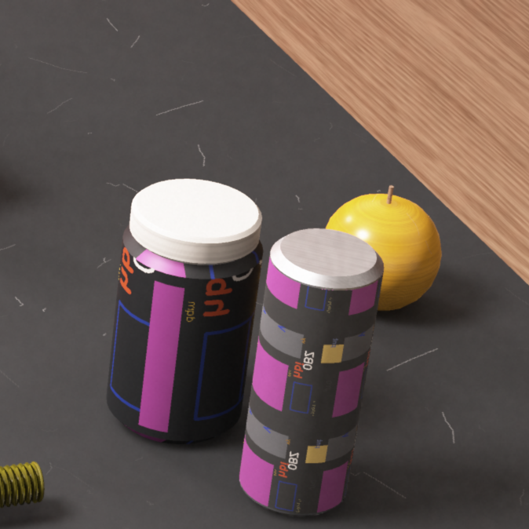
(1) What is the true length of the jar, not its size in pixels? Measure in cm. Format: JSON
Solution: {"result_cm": 13.1}
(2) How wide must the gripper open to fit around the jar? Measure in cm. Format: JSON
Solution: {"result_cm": 6.8}
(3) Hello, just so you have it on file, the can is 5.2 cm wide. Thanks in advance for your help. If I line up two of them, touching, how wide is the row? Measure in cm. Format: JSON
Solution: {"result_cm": 10.4}
